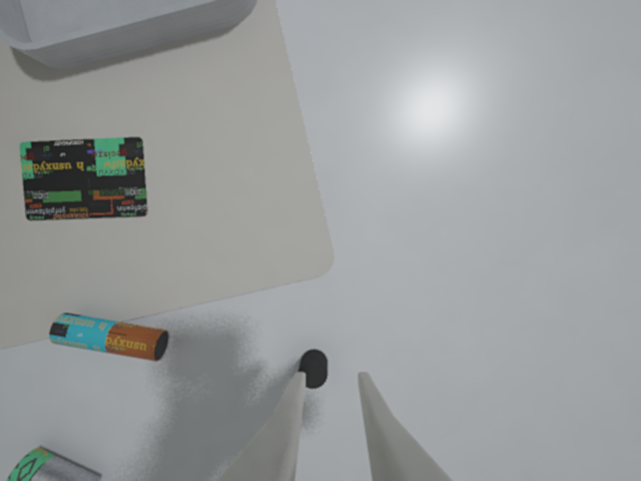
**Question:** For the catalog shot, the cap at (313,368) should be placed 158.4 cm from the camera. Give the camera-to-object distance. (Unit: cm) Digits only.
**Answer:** 22.8

